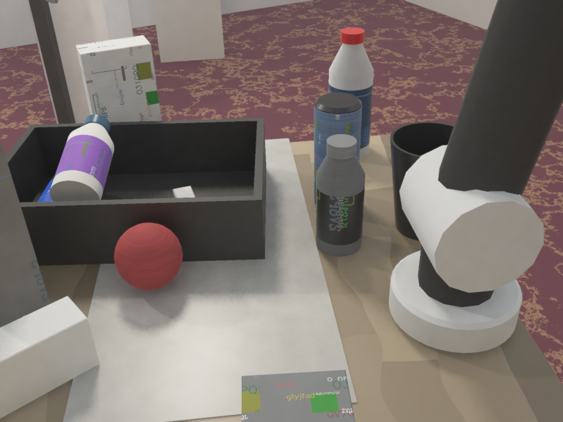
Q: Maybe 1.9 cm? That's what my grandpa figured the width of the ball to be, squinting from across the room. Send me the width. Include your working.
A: Depth ≈ 59.4 cm
Endpoints: (124, 280), (172, 232)
Span in pixels = √((172 - 124)² + (280 - 232)²) = 68 px
Focal length ≈ 610 px
True span = depth × span in pixels / focal length = 59.4 × 68 / 610 = 6.6 cm
